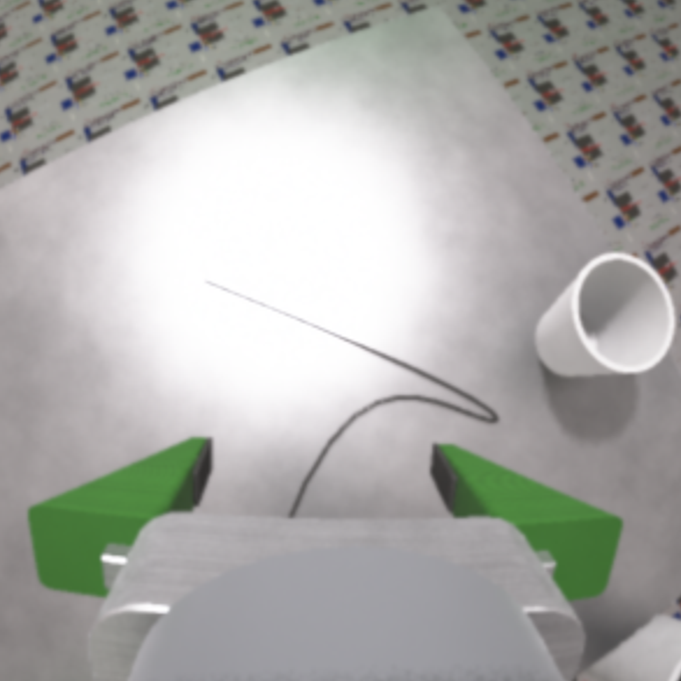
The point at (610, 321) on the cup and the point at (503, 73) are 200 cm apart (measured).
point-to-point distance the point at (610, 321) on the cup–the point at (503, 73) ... 200 cm
